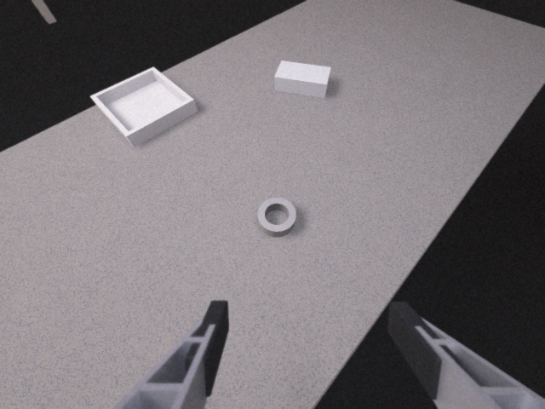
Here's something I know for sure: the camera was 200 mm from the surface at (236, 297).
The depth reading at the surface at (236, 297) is 200 mm.
